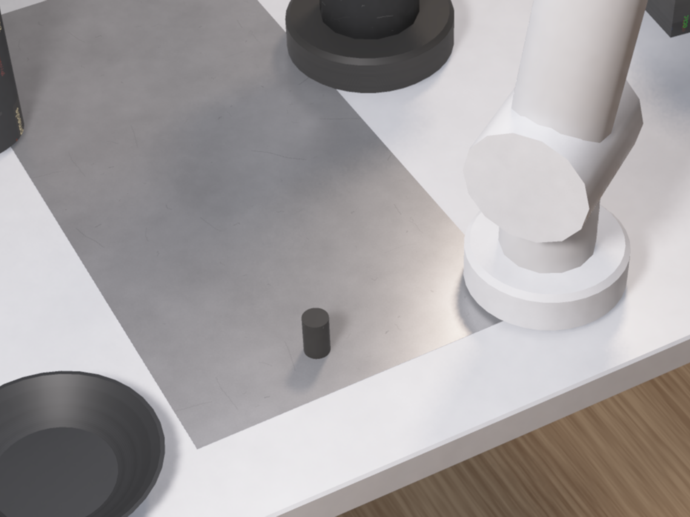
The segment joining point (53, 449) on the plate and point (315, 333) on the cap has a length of 189 mm.
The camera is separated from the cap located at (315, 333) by 1117 mm.
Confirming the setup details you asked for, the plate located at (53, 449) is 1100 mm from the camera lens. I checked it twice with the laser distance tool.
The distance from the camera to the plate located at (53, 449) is 1100 mm.
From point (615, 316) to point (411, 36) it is 324 mm.
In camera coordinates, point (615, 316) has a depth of 1178 mm.
